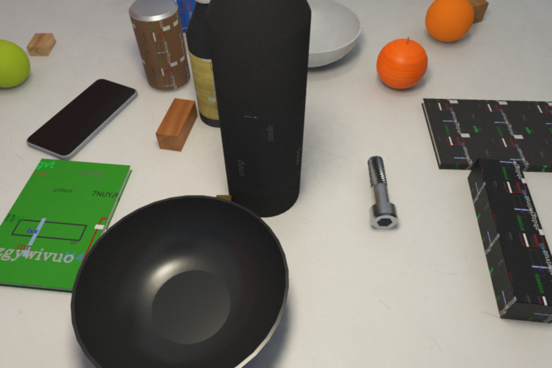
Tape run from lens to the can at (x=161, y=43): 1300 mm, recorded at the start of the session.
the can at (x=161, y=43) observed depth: 1300 mm
